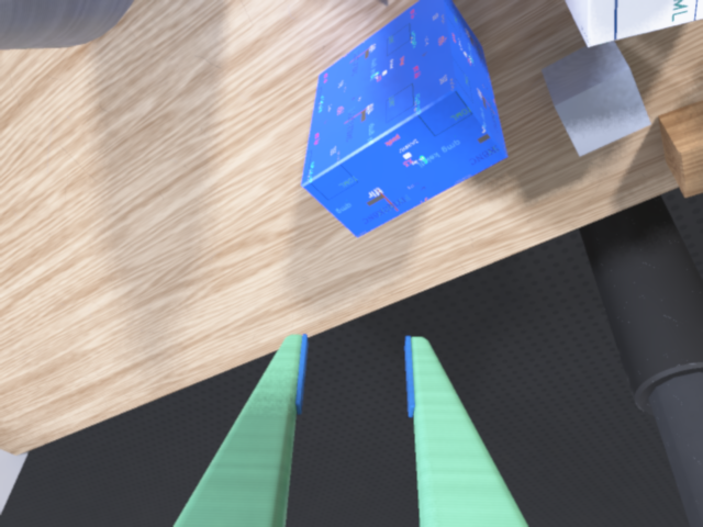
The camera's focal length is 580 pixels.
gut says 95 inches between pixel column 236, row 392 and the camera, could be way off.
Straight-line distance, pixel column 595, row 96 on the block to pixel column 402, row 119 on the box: 4.4 inches.
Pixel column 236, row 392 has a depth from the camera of 69.2 inches.
